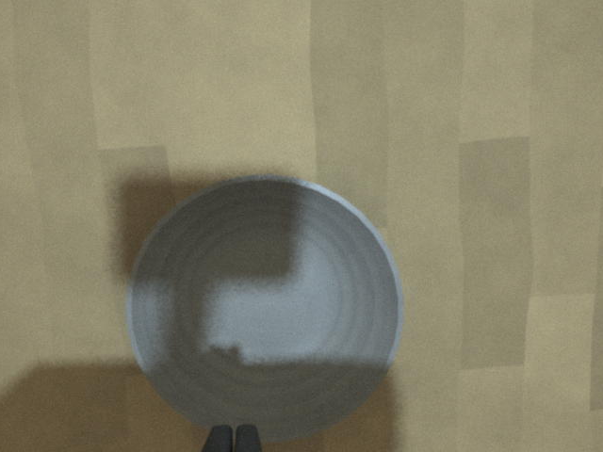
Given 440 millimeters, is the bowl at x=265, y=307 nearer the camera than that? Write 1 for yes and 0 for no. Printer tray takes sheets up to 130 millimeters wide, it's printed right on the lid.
1
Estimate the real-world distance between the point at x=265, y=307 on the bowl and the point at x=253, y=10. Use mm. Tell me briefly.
170 millimeters or so.
